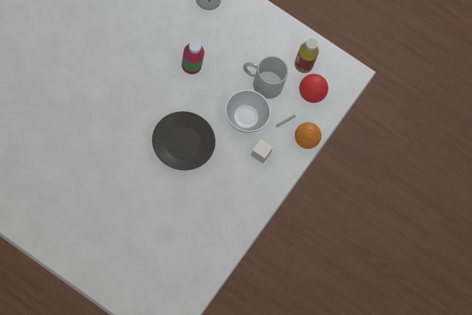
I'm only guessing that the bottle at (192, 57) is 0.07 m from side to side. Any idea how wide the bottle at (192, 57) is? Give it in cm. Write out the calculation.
Distance ≈ 311.2 cm
Endpoints: (183, 55), (202, 59)
Apparent size = sqrt((202 - 183)^2 + (59 - 55)^2) = 19 px
Focal length ≈ 1230 px
True size = distance * apparent size / focal length = 311.2 * 19 / 1230 = 4.8 cm
